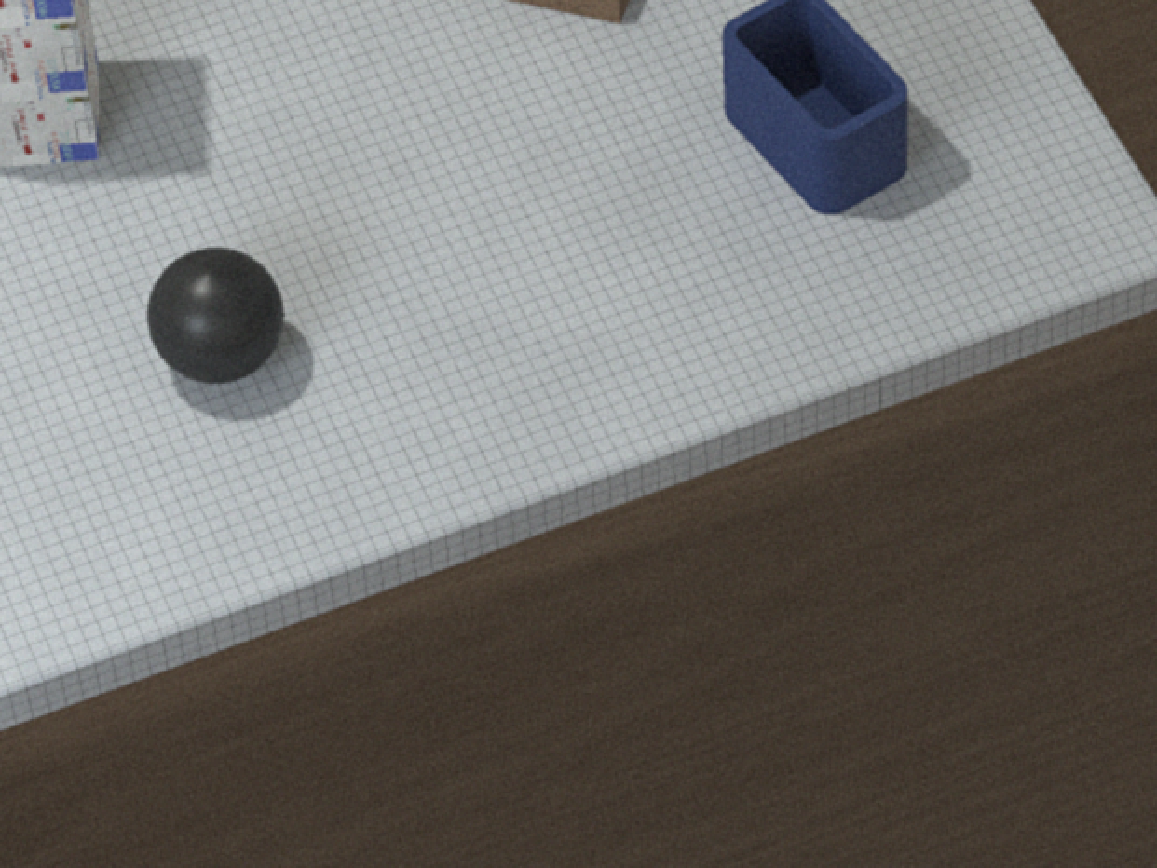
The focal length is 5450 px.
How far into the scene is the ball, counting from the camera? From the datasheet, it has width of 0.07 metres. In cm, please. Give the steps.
Physical size: about 7.0 cm (as stated)
Opposite edges: (146, 315), (284, 315)
Apparent size = 284 - 146 = 138 px
Distance from the camera = focal length * physical size / apparent size = 5450 * 7.0 / 138 = 276.4 cm
